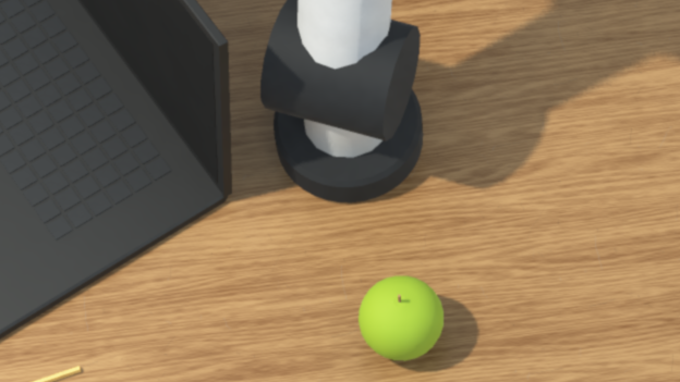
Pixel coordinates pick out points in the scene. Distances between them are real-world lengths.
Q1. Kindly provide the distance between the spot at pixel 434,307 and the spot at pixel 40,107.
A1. 1.3 ft

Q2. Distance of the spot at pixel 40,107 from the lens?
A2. 6.4 ft

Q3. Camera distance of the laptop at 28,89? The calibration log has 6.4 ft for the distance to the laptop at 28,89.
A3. 6.4 ft

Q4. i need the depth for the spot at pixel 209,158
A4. 6.1 ft

